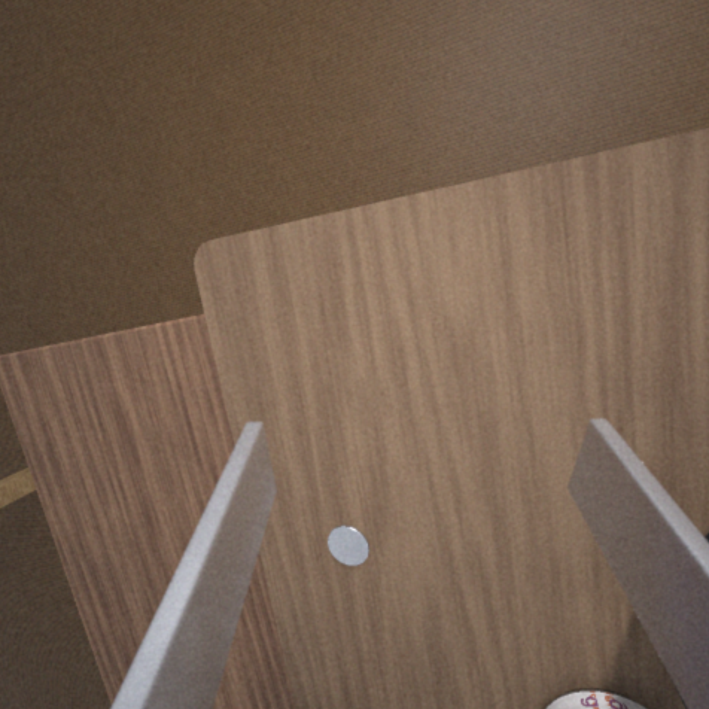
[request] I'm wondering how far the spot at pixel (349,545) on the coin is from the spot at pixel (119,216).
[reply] 126 cm.
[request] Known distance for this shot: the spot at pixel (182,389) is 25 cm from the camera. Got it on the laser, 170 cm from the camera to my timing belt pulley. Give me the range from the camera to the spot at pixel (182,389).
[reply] 25 cm.
